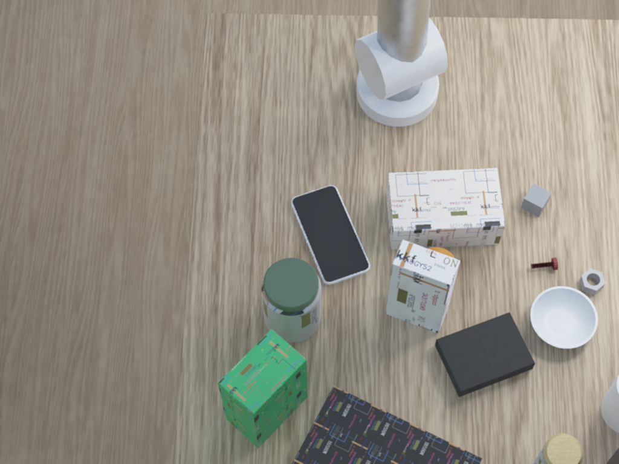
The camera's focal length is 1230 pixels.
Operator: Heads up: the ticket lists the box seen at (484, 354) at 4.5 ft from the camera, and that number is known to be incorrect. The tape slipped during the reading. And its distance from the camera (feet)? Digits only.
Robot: 5.9
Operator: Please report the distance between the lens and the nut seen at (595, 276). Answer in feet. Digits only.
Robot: 6.1
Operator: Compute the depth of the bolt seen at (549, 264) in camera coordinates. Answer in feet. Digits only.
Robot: 6.1
